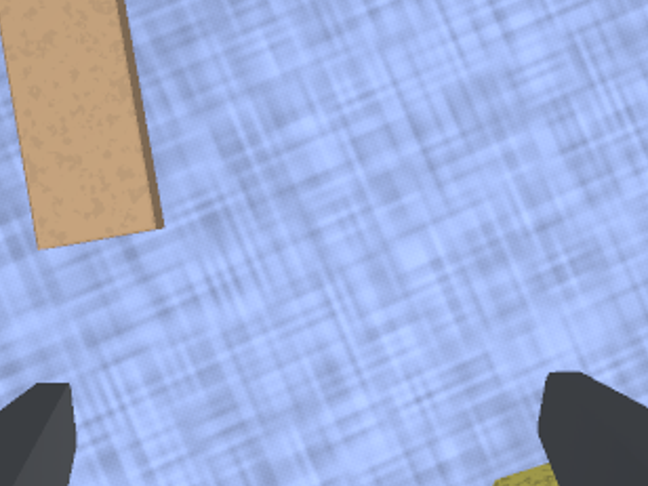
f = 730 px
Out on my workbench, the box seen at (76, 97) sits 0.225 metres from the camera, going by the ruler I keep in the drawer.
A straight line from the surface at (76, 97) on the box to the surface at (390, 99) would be 0.113 metres long.
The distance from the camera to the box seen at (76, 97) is 0.225 metres.
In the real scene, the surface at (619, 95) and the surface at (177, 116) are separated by 0.166 metres, point to point.
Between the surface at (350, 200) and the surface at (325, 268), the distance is 0.026 metres.
